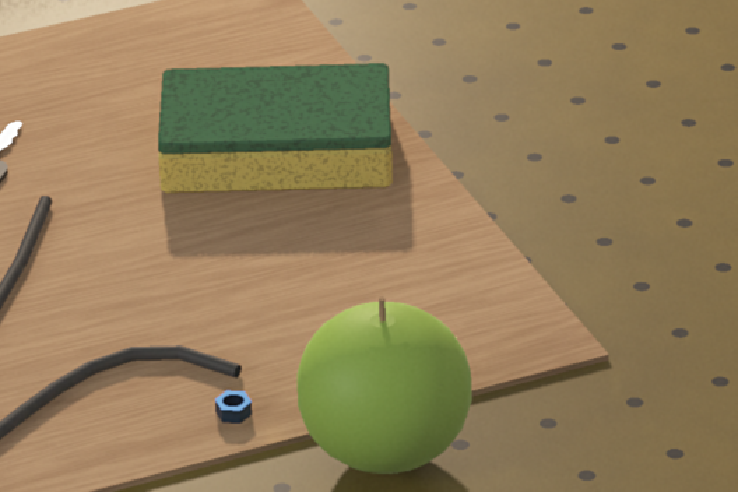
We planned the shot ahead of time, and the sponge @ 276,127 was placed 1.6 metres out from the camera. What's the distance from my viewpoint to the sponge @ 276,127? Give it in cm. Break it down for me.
Depth ≈ 160.0 cm (given)
So the depth is 160.0 cm.
